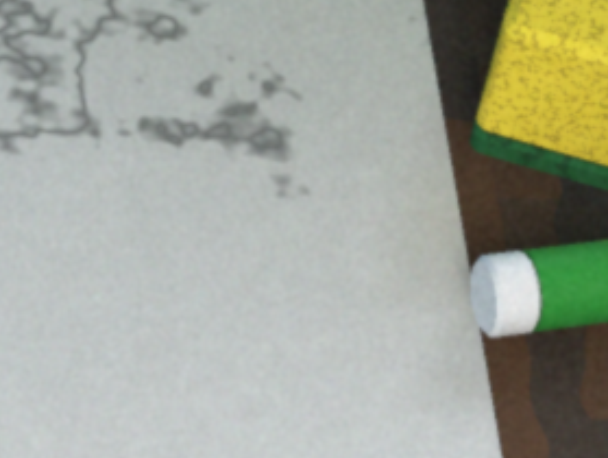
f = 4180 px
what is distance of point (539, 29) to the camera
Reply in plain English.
That's 82.4 centimeters.
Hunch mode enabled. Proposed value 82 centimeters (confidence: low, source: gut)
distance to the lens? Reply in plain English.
82.4 centimeters, roughly.
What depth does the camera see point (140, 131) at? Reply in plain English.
84 centimeters or so.
